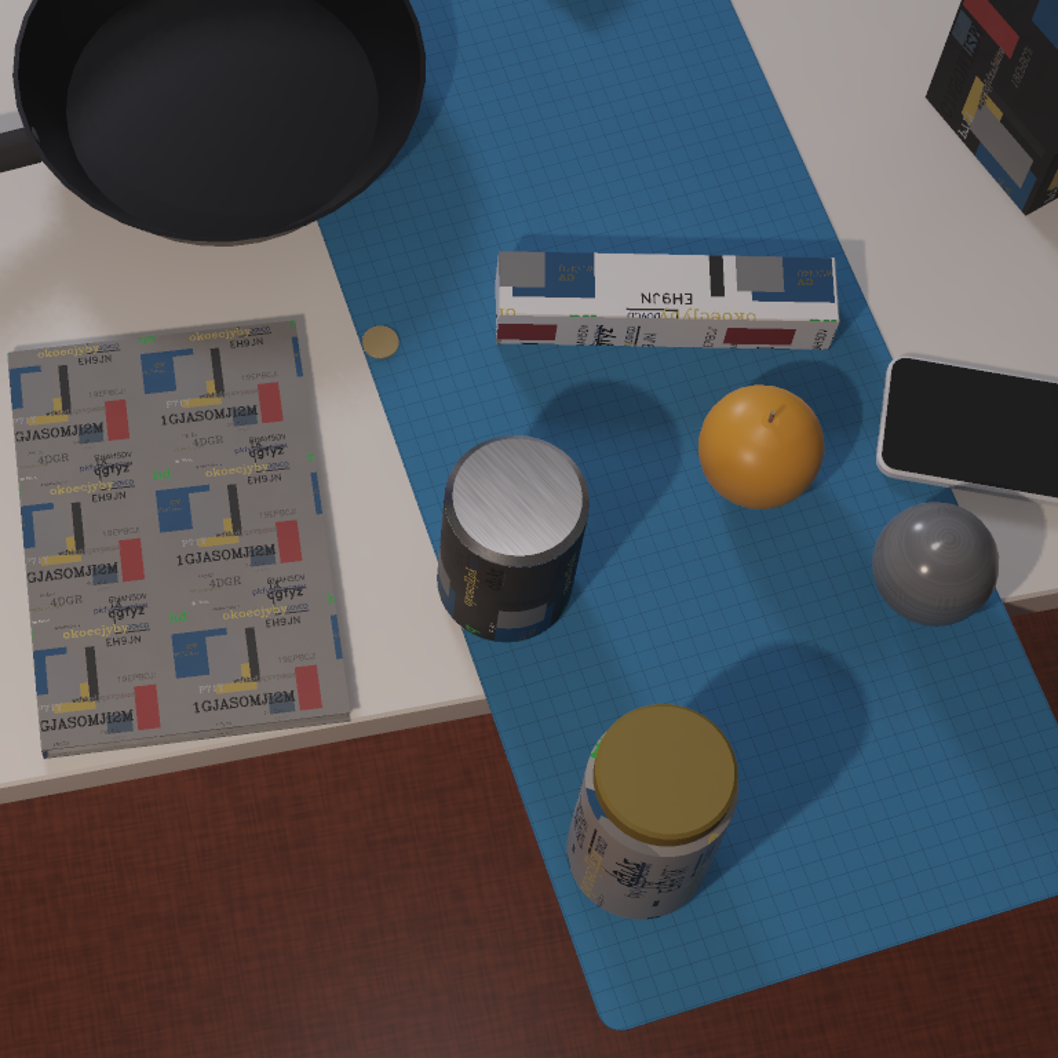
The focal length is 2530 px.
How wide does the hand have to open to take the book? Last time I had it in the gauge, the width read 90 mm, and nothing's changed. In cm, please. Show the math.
Physical size ~ 9.0 cm (from the question)
No estimate is needed, so the answer is 9.0 cm.
